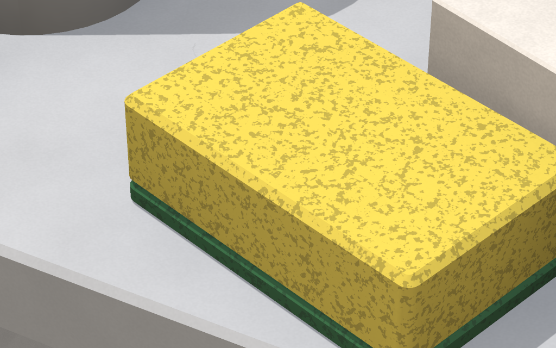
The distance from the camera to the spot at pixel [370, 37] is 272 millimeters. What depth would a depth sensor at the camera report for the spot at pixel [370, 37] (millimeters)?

272 millimeters

